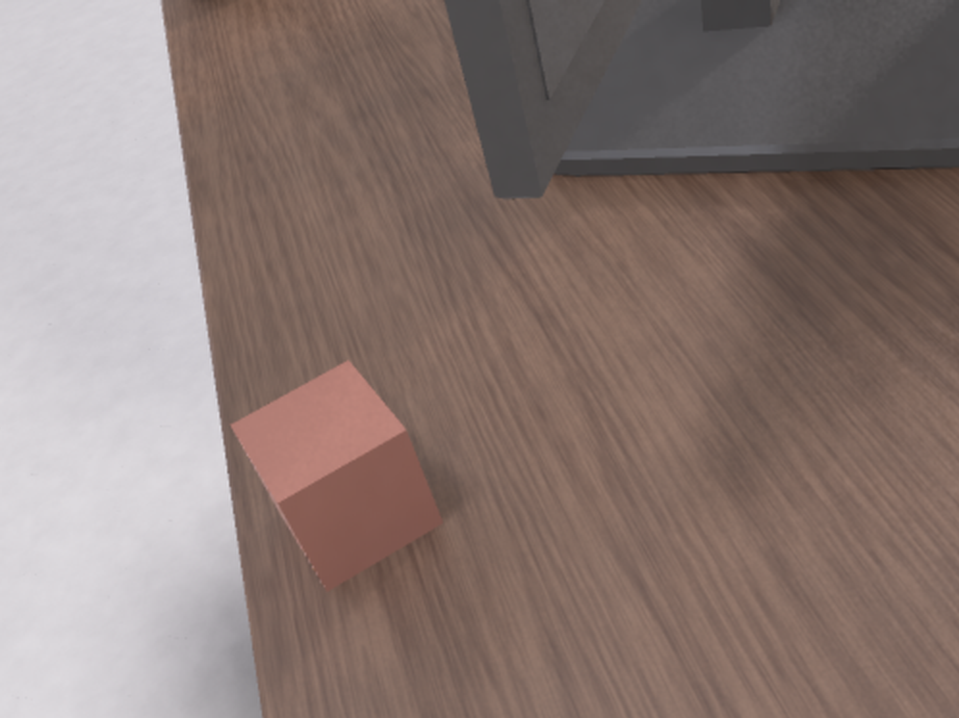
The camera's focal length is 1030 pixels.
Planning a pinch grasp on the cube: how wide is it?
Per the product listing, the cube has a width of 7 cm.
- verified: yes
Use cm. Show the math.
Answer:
Physical span = 7.0 cm (given)
So the width is 7.0 cm.
